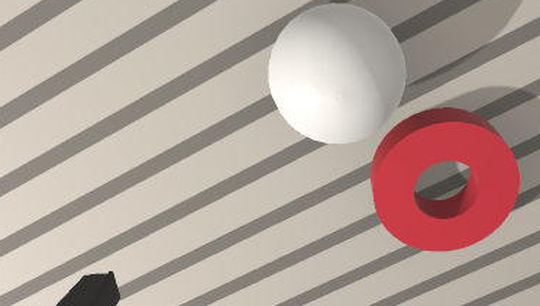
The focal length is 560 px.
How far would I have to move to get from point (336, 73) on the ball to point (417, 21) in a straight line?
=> 6.7 centimeters
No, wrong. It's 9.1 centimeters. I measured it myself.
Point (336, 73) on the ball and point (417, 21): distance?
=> 9.1 centimeters
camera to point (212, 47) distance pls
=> 35.4 centimeters
